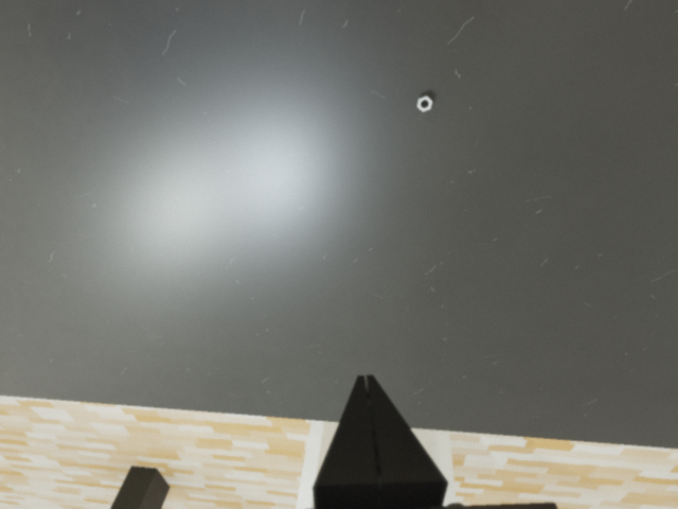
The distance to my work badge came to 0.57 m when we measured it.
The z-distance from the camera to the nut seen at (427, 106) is 0.296 m.
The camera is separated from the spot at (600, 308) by 0.4 m.
